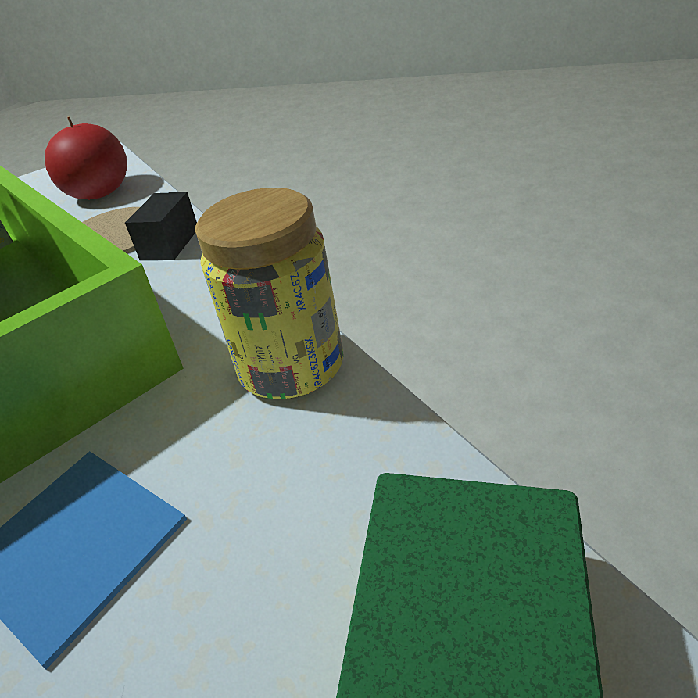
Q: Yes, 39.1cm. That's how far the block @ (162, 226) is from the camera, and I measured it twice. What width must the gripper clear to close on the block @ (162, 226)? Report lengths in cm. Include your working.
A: Depth ≈ 39.1 cm (given)
Endpoints: (130, 237), (195, 216)
Span in the image = √((195 - 130)² + (237 - 216)²) = 68 px
Focal length ≈ 580 px
Real span = depth × span in the image / focal length = 39.1 × 68 / 580 = 4.6 cm
